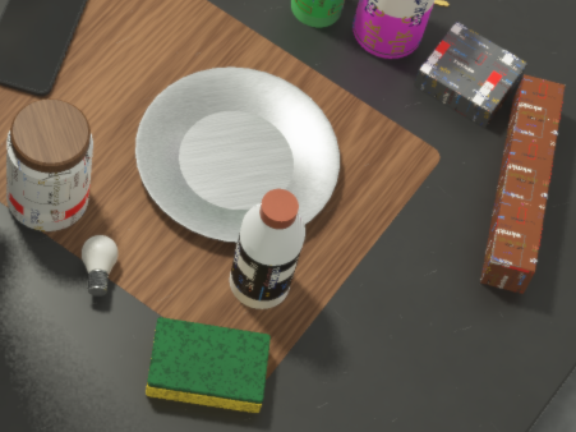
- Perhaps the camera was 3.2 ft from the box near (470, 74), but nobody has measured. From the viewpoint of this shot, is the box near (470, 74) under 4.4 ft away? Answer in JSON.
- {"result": false}
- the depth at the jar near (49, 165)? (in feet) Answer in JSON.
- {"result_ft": 4.7}
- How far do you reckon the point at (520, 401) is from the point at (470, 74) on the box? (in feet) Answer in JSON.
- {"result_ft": 1}
